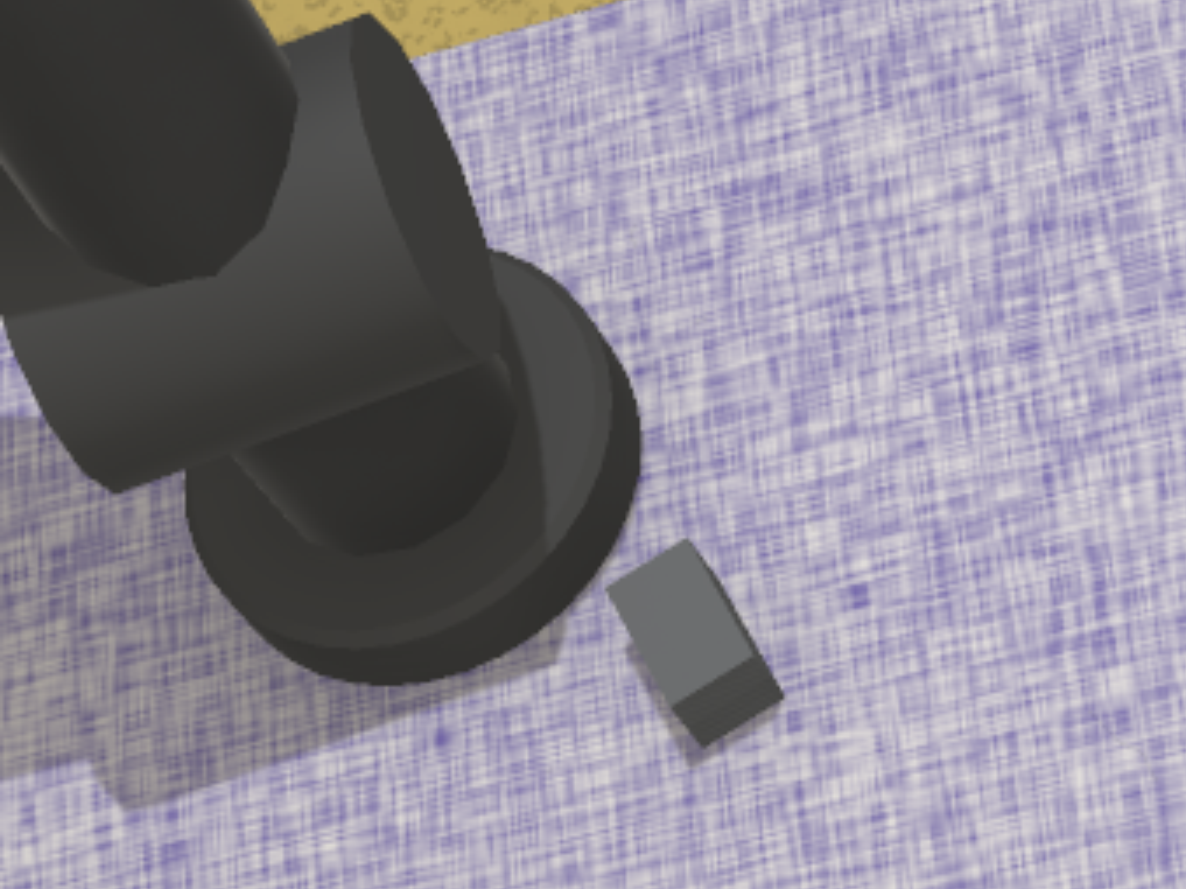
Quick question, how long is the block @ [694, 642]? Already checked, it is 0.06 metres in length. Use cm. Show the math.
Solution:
Physical size ~ 6.0 cm (as stated)
There's nothing to calculate: the length is 6.0 cm.
